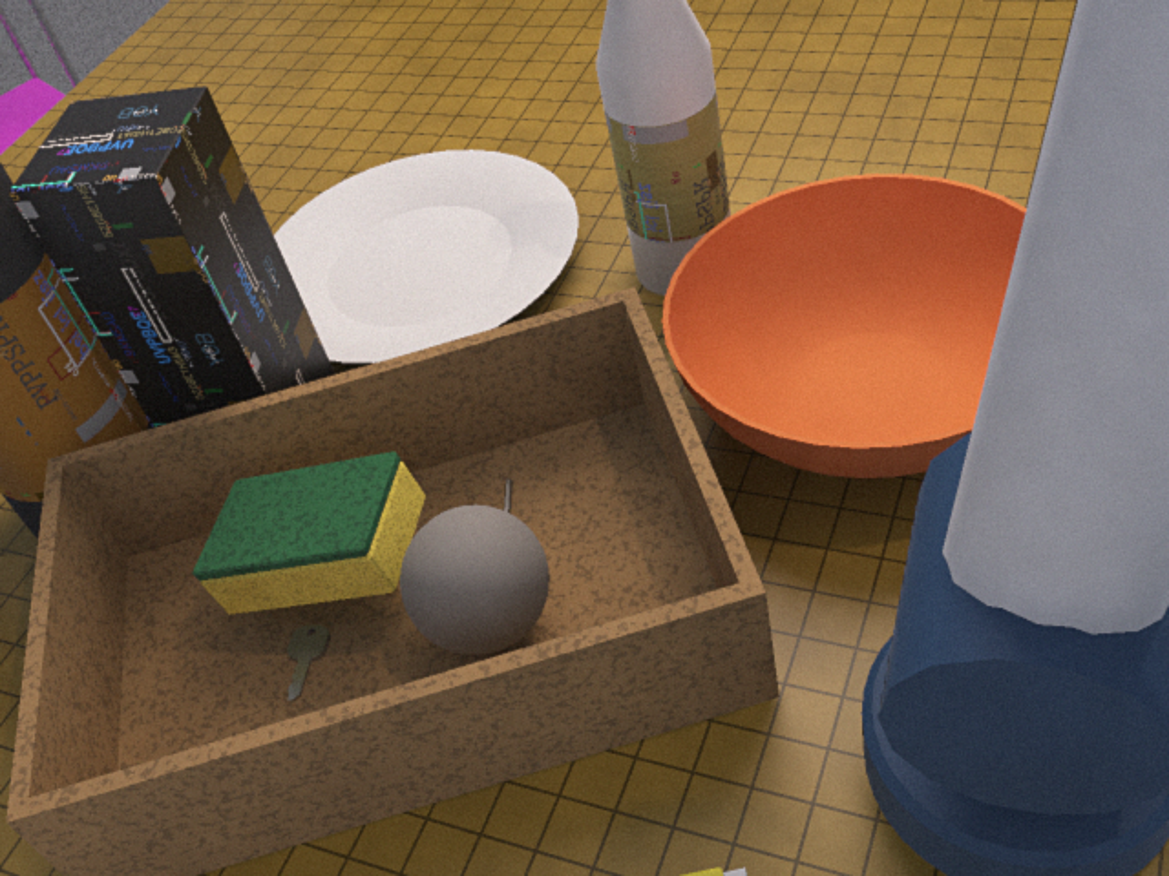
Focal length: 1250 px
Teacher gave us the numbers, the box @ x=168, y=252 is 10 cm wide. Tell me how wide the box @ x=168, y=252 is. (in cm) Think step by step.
Physical span = 10.0 cm (as stated)
Answer: 10.0 cm
